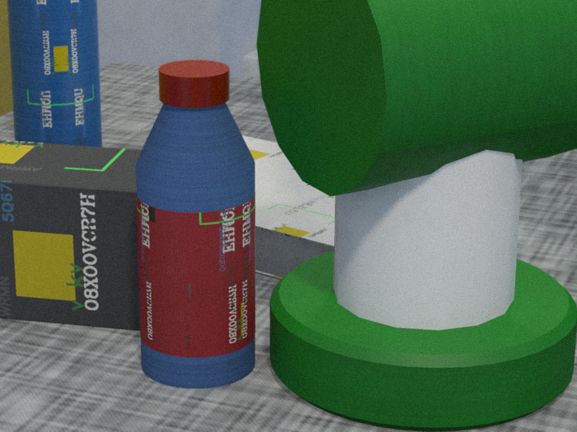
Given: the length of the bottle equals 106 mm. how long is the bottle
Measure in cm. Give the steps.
Actual span = 10.6 cm (given)
No estimate is needed, so the answer is 10.6 cm.
